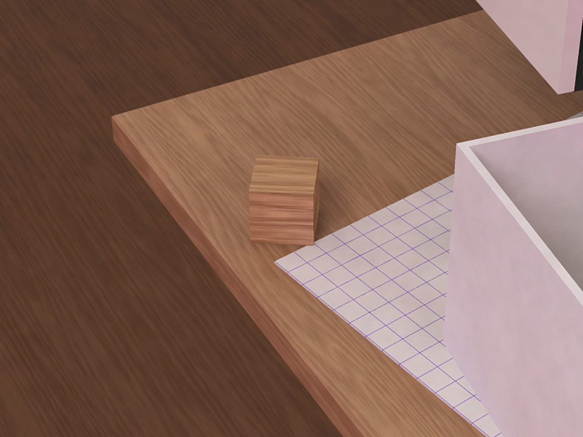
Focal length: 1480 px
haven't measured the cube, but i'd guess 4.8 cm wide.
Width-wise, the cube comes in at 5.3 cm.
